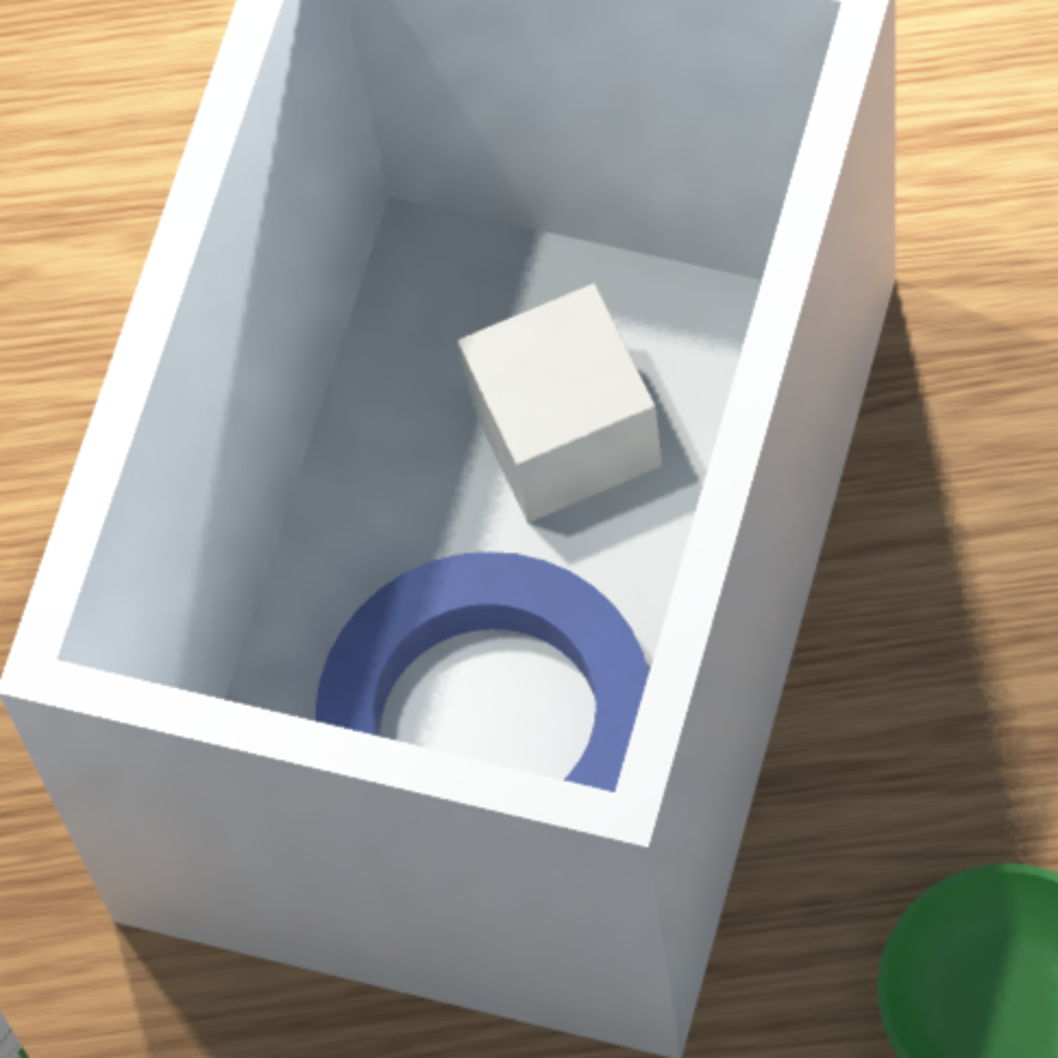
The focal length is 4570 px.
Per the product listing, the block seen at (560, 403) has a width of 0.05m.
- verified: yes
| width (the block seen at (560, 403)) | 0.05m |
